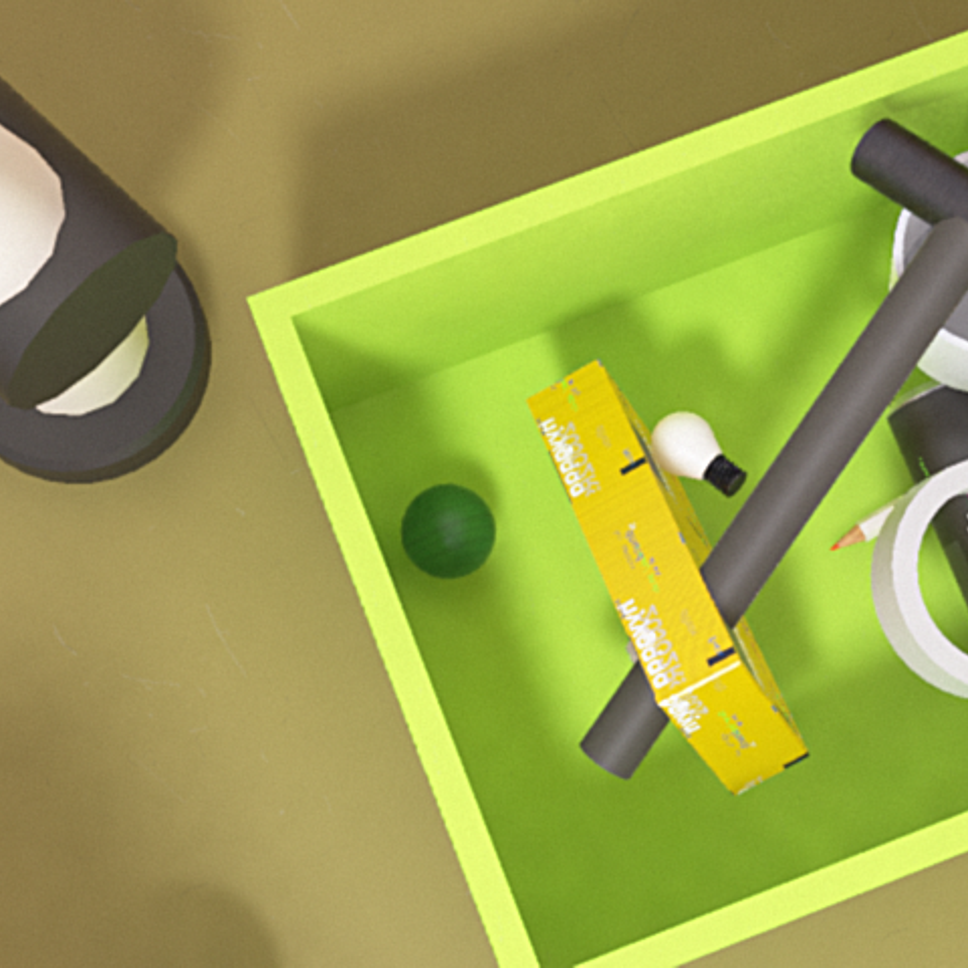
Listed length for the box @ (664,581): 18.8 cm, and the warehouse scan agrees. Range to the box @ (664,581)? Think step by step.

Actual size: about 18.8 cm (your figure)
Opposite edges: (566, 377), (758, 781)
Apparent size = sqrt((758 - 566)^2 + (781 - 377)^2) = 447 px
Focal length: about 2490 px
Distance from the camera = focal length * actual size / apparent size = 2490 * 18.8 / 447 = 104.7 cm
